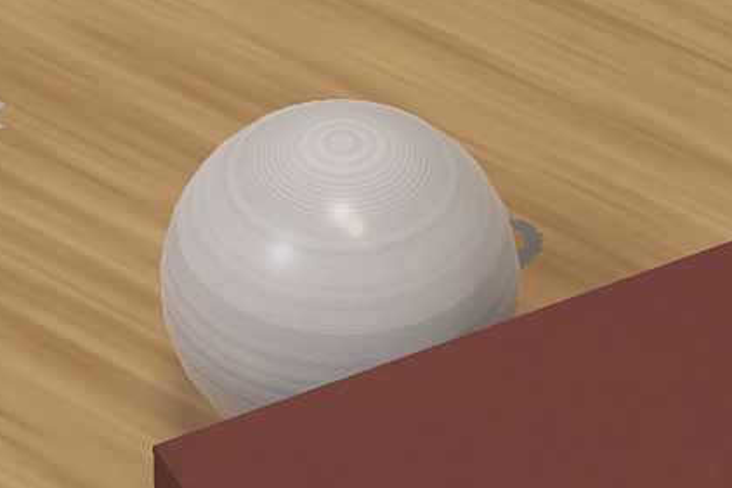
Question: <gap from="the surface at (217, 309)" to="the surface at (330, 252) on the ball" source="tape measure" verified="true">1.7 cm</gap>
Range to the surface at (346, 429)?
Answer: 46.9 cm

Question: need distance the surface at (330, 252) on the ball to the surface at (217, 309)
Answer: 1.7 cm

